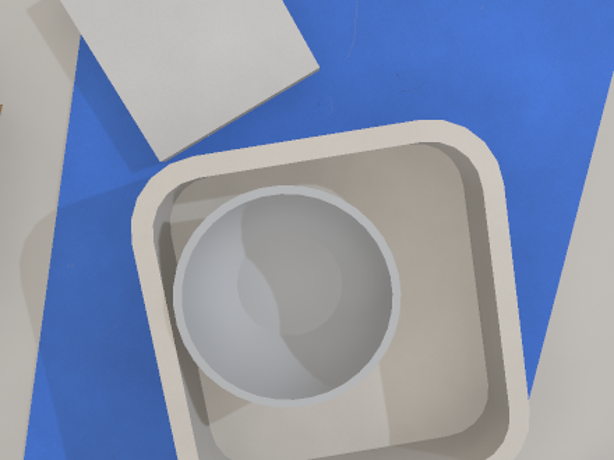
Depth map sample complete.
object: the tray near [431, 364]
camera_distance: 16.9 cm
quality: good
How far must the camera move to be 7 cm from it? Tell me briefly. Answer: It works out to 9.9 cm.
